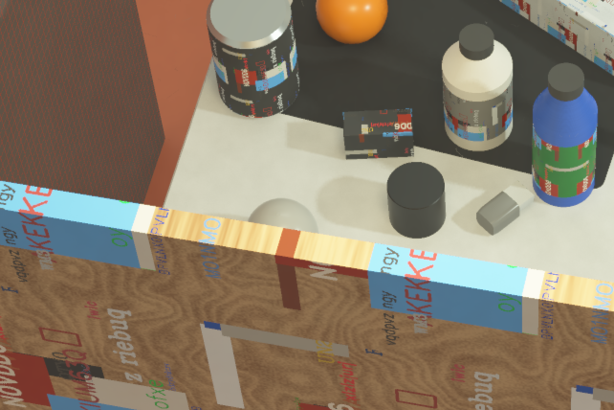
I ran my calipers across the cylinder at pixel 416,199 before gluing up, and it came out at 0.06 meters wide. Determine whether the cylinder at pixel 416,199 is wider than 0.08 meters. Nope
